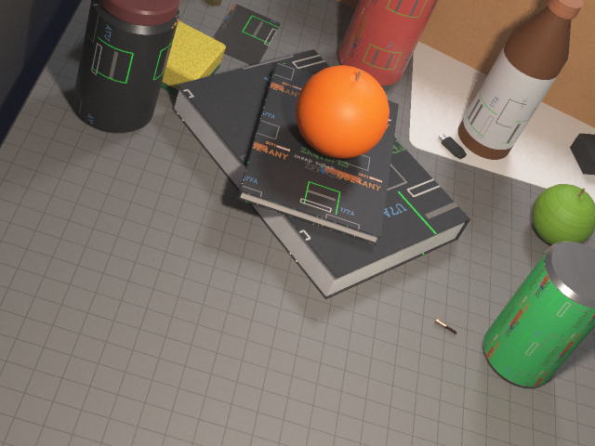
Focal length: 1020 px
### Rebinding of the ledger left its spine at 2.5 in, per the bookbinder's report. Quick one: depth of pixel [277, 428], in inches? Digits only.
30

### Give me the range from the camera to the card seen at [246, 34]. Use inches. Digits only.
41.8

